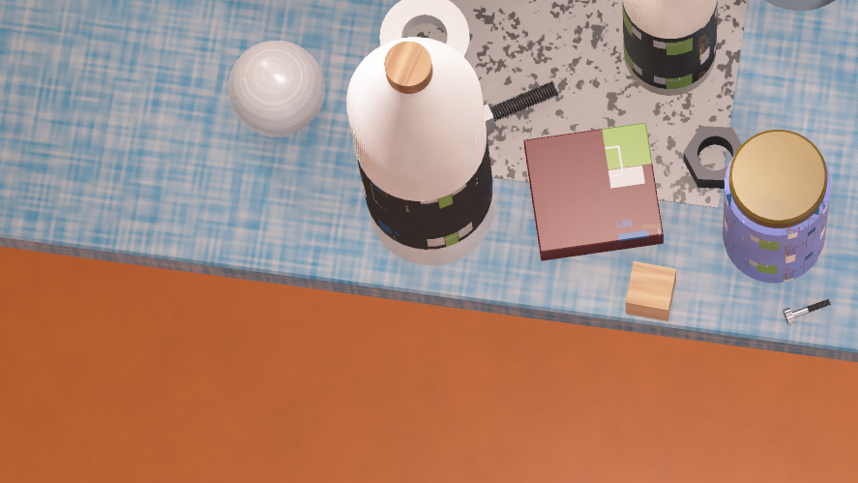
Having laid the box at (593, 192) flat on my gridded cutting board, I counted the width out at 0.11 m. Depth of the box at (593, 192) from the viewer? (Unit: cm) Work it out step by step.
Real size ≈ 11.0 cm (from the question)
Edge pixels: (532, 200), (655, 182)
Size in pixels = √((655 − 532)² + (200 − 182)²) = 124 px
Focal length ≈ 4730 px
Distance = focal length × real size / size in pixels = 4730 × 11.0 / 124 = 419.6 cm
